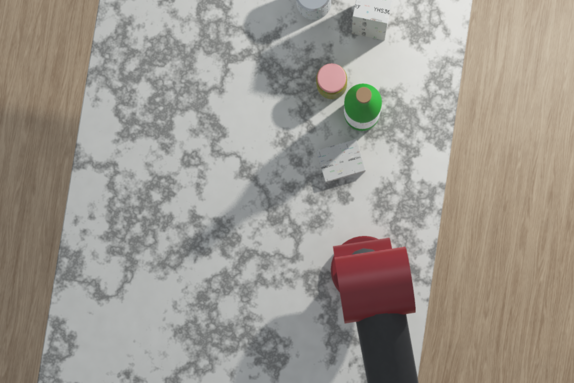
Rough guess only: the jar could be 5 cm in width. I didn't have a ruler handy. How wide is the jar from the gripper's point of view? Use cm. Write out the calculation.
Depth ≈ 330.0 cm
Opposite edges: (316, 81), (346, 81)
Apparent size = 346 - 316 = 30 px
Focal length ≈ 1600 px
True size = depth × apparent size / focal length = 330.0 × 30 / 1600 = 6.2 cm
